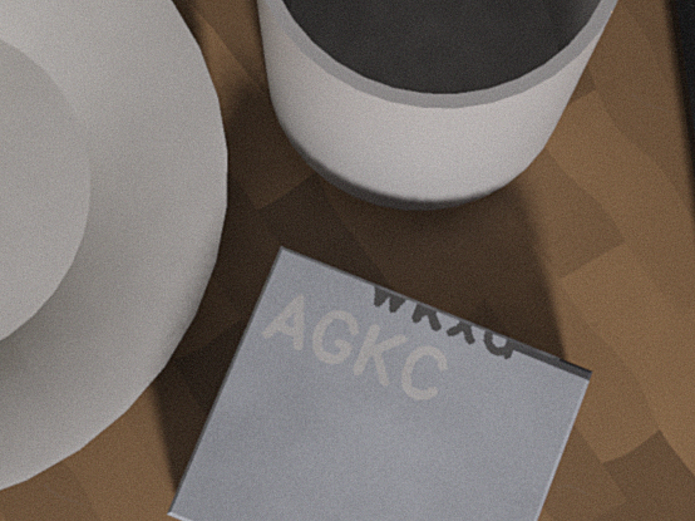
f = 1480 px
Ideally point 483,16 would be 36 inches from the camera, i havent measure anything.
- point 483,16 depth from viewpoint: 15 inches
